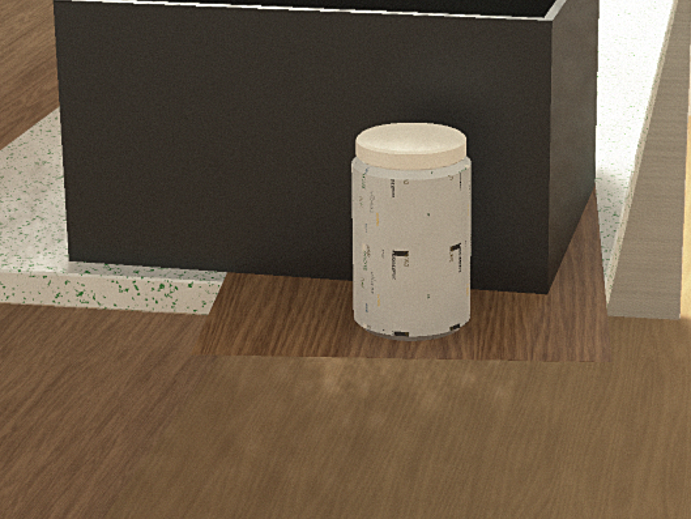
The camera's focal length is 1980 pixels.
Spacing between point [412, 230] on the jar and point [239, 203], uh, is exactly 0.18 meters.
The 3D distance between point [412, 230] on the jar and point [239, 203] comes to 0.18 meters.
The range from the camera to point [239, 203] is 1.36 meters.
